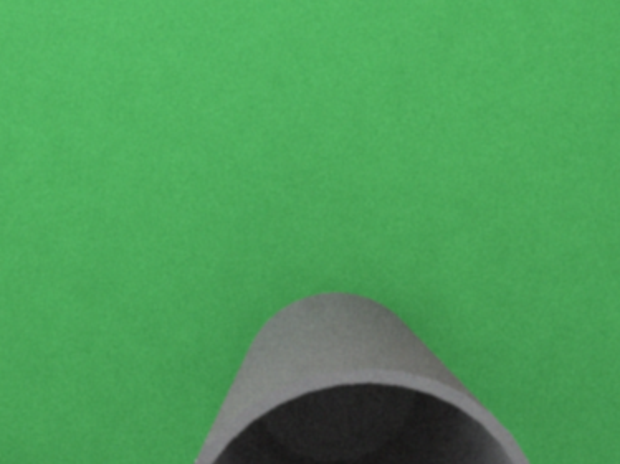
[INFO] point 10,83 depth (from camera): 0.3m
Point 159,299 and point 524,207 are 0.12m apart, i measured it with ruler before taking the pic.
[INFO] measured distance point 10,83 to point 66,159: 0.03m
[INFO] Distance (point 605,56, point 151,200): 0.15m
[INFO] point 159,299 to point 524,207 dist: 0.12m
